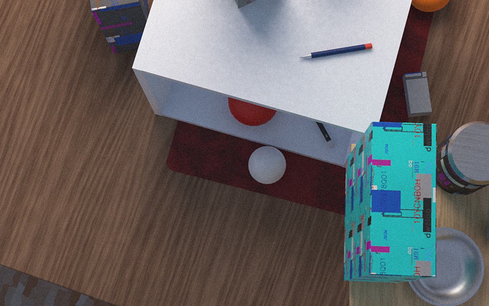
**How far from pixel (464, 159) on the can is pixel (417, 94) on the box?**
About 39.5 centimeters.

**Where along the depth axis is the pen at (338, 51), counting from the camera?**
About 114.1 centimeters.

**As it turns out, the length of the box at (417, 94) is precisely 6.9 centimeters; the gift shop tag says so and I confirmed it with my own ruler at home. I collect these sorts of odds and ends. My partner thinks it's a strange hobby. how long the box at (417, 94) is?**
6.9 centimeters.

